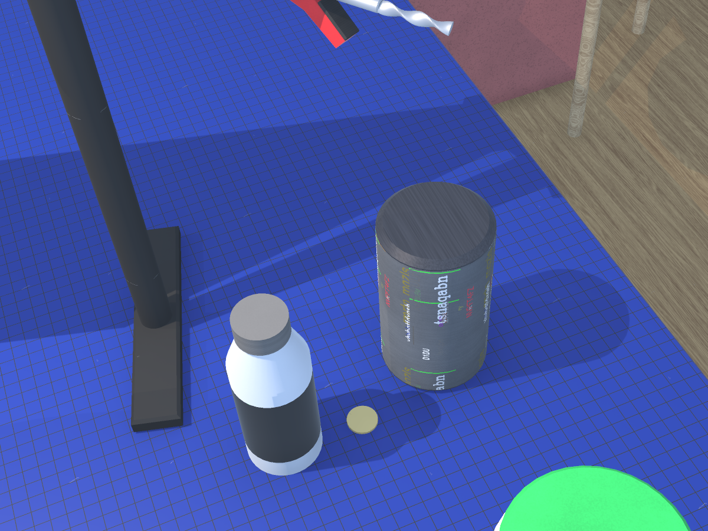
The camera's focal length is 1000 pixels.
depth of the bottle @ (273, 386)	20.2 inches.
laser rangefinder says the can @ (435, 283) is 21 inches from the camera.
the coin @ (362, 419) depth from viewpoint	23.8 inches.
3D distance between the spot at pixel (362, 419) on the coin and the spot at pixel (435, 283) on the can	4.6 inches.
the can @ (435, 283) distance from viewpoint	21 inches.
